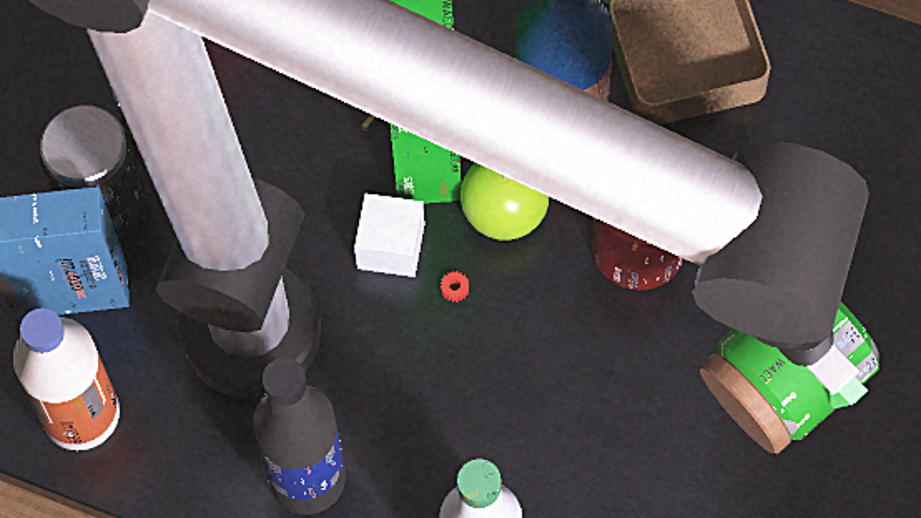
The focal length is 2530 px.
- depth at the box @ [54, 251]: 193cm
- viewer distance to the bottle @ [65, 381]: 187cm
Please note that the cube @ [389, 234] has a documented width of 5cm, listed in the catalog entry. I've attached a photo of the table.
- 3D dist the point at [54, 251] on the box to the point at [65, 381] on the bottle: 11cm
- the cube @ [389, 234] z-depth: 200cm
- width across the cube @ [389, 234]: 5cm
